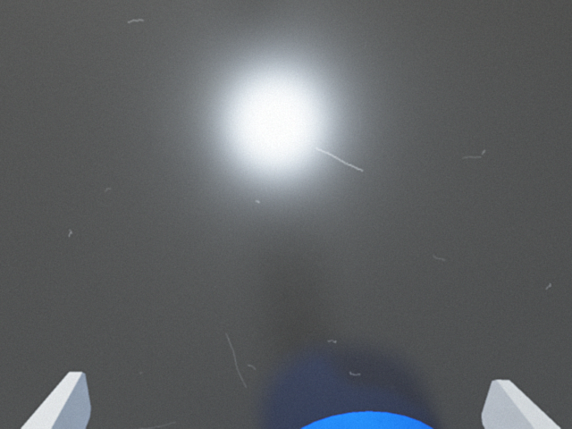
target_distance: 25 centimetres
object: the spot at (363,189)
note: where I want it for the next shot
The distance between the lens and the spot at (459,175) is 16.8 centimetres.
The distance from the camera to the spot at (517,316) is 19.8 centimetres.
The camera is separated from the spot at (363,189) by 16.7 centimetres.
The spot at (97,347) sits 19 centimetres from the camera.
